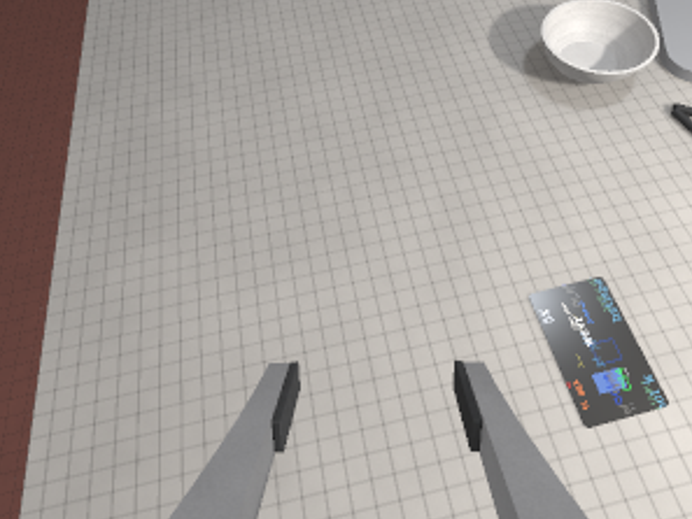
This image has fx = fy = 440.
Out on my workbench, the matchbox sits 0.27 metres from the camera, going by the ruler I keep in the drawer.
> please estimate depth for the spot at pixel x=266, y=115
0.38 metres
